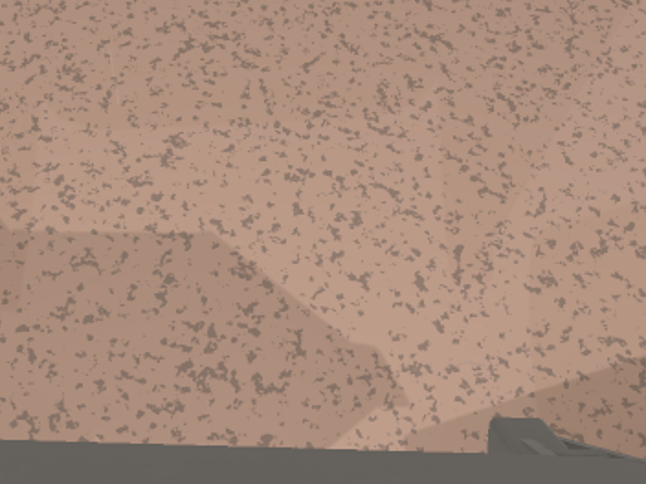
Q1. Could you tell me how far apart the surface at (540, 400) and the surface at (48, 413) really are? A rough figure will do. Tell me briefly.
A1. 8 cm

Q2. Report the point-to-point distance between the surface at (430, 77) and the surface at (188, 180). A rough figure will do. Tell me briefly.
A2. About 6 cm apart.

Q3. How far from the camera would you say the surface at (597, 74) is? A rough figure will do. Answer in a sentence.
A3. The depth is 21 cm.

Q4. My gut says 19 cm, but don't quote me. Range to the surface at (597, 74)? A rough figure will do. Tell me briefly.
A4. Looks like 21 cm.

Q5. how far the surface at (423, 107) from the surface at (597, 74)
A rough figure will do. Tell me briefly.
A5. About 4 cm apart.

